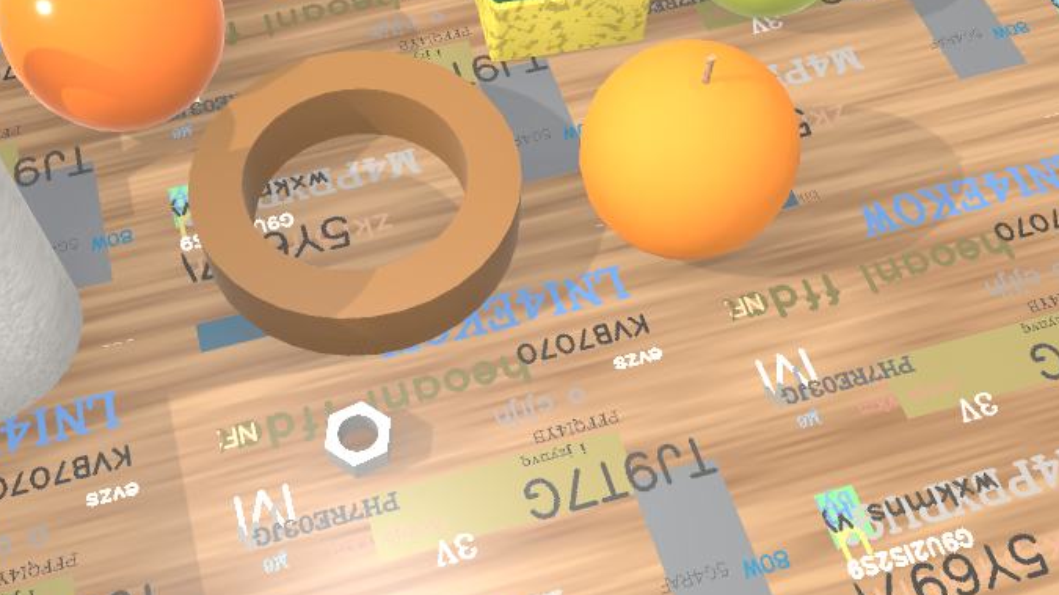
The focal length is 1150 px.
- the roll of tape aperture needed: 110 mm
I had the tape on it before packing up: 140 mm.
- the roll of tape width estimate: 140 mm
